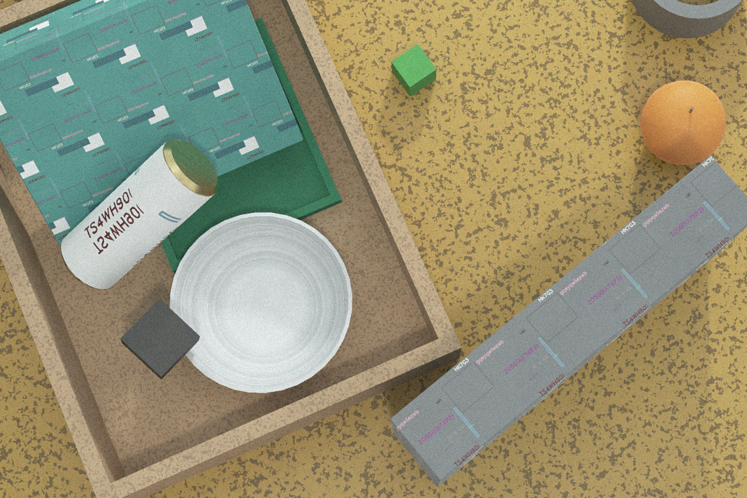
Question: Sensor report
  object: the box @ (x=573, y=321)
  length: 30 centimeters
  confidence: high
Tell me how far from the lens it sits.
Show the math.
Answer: Real size = 30.0 cm (as stated)
Opposite edges: (411, 455), (736, 184)
Size in the image = √((736 - 411)² + (455 - 184)²) = 423 px
Focal length ≈ 1390 px
Depth = focal length × real size / size in the image = 1390 × 30.0 / 423 = 98.6 cm
